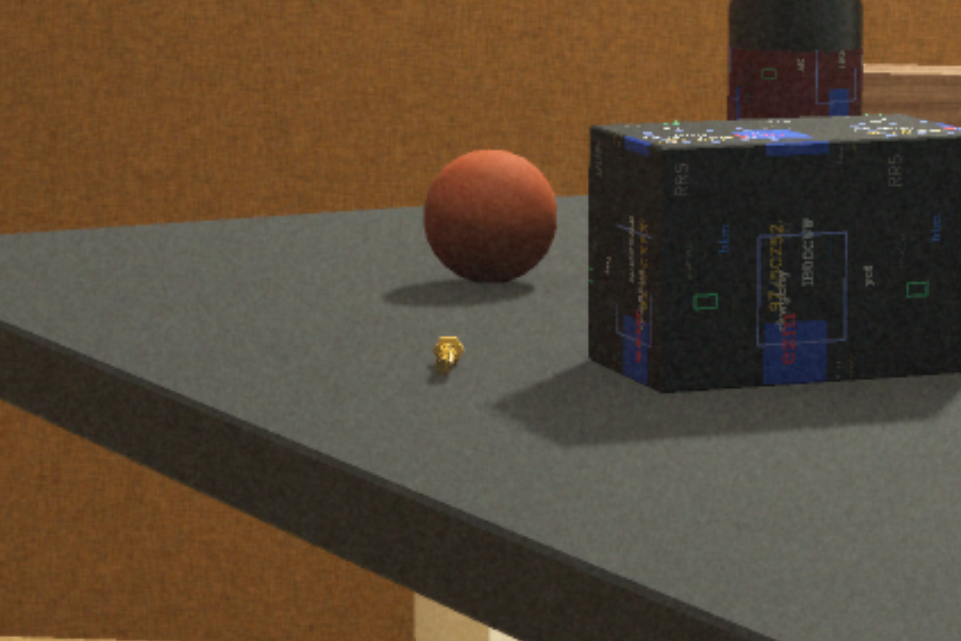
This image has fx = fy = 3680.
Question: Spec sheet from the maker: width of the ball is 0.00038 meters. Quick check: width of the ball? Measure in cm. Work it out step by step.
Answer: 0.00038 meters can't be right, so I'll go by the picture.
Depth ≈ 142.7 cm
Edges: (423, 217), (555, 217)
Size in the image = 555 − 423 = 132 px
Physical size = depth × size in the image ÷ focal length = 142.7 × 132 ÷ 3680 = 5.1 cm
